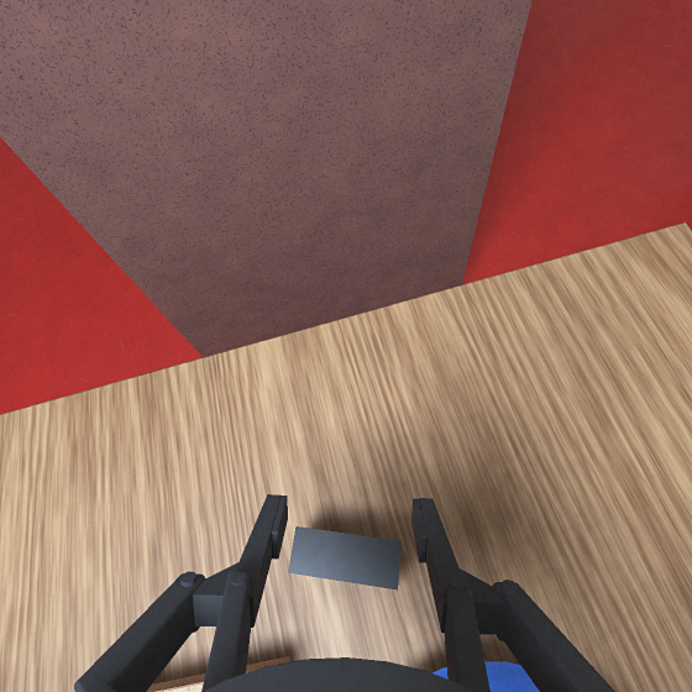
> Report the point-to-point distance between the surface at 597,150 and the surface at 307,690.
~149.9 cm.
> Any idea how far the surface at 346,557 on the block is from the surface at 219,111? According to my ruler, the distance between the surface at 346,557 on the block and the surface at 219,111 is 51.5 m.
It looks closer to 51.5 cm, so I'd double-check that 51.5 m.
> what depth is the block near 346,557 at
~26.3 cm.
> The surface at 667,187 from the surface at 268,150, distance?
~111 cm.
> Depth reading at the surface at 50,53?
~44.6 cm.
